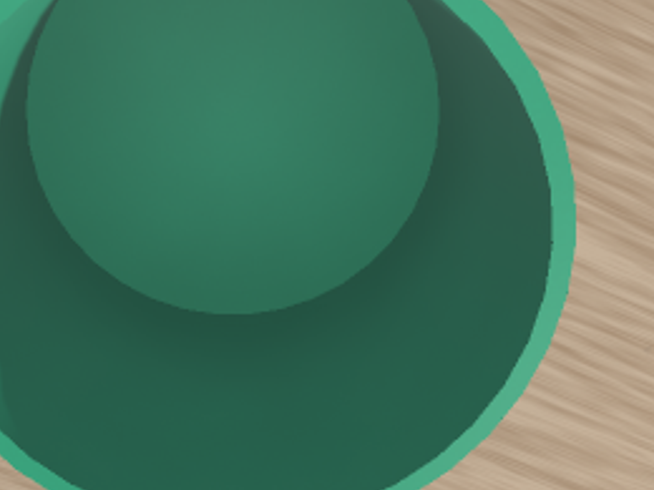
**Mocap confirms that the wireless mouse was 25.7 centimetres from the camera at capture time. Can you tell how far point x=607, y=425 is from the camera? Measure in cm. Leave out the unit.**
23.2

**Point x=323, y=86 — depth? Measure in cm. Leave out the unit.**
19.3

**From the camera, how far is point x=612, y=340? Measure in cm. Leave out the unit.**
22.4

